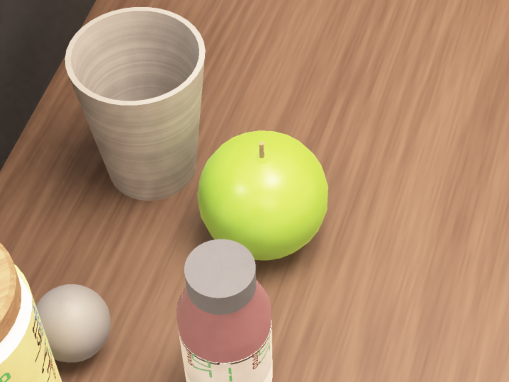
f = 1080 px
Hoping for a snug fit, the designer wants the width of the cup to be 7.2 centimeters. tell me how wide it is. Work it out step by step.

Depth ~ 55.9 cm
Opposite edges: (78, 98), (200, 108)
Span in pixels = sqrt((200 - 78)**2 + (108 - 98)**2) = 122 px
Real span = depth * span in pixels / focal length = 55.9 * 122 / 1080 = 6.3 cm
